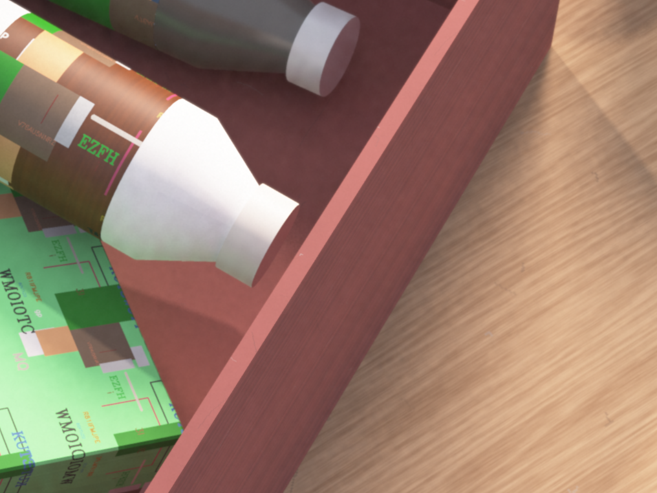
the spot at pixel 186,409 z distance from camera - 69 cm
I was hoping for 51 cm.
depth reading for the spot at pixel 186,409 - 69 cm
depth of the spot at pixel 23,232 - 67 cm
